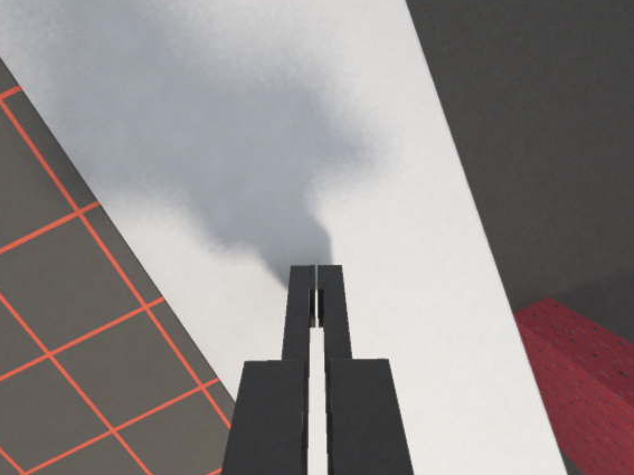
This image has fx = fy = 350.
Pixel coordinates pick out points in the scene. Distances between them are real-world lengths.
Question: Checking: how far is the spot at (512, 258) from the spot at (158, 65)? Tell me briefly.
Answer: About 1.229 m apart.

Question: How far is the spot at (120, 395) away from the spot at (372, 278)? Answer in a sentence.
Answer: I get 0.142 m.

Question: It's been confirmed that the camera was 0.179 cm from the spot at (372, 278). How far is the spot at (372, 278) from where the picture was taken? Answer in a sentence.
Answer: That 0.179 cm doesn't fit this picture. I'd estimate 0.179 m.

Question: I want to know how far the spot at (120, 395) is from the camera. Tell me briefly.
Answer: Roughly 0.179 m from the viewpoint.

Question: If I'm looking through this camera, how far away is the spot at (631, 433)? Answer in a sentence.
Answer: I'd estimate 0.816 m.

